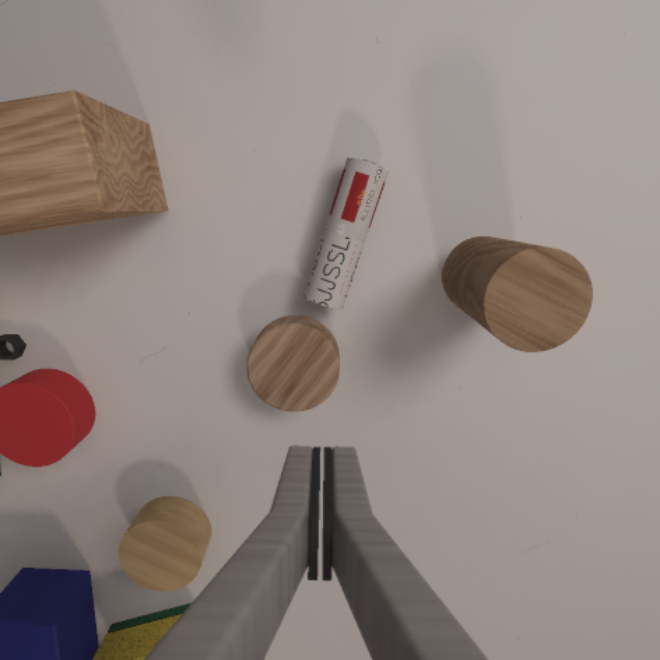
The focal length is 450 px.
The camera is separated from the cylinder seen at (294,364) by 23cm.
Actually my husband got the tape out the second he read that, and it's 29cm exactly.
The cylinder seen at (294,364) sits 29cm from the camera.
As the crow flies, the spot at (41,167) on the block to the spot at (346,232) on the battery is 16cm.
